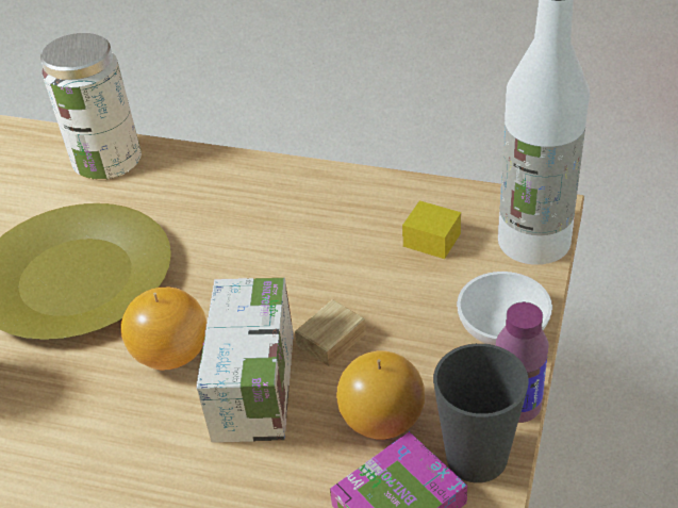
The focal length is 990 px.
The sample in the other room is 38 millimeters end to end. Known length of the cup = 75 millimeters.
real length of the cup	75 millimeters
